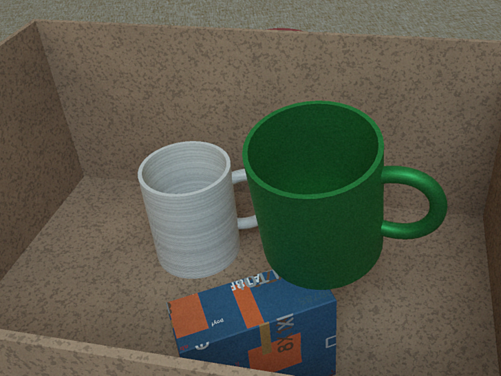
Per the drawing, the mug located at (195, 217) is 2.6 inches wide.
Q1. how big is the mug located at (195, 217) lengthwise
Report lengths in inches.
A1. 4.3

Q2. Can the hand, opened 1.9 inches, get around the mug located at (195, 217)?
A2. nope

